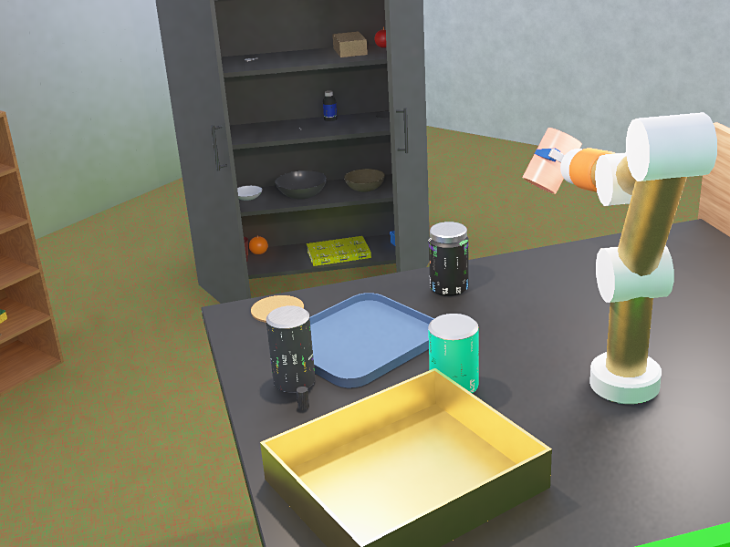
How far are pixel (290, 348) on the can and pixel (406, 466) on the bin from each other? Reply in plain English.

Roughly 0.26 m in a straight line.

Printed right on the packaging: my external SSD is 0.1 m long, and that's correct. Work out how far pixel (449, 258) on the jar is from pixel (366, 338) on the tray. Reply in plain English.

Straight line: 0.22 m.

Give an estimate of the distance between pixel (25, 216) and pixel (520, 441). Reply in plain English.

2.09 m or so.

